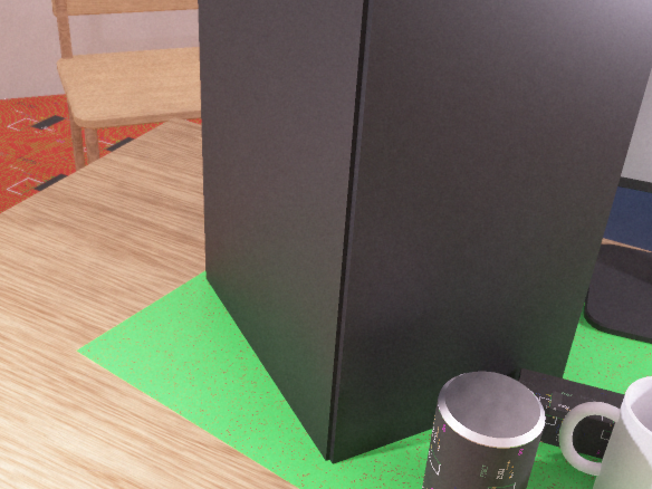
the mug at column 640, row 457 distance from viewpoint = 56 cm
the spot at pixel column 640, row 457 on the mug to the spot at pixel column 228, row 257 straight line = 39.9 cm
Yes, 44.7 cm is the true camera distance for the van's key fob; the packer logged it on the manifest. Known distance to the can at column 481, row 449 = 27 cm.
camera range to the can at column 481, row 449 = 27 cm
